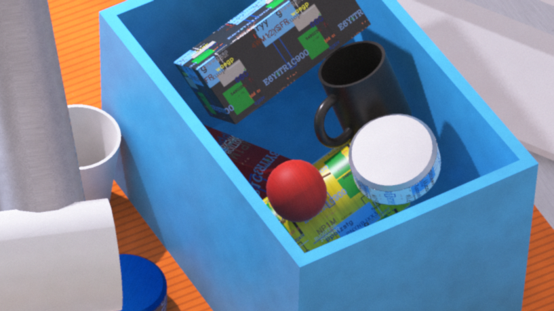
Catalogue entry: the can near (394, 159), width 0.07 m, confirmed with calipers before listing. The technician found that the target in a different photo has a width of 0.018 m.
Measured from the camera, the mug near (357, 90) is 2.74 m away.
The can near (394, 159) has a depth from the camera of 2.72 m.
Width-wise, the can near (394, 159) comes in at 0.07 m.
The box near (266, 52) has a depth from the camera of 2.76 m.
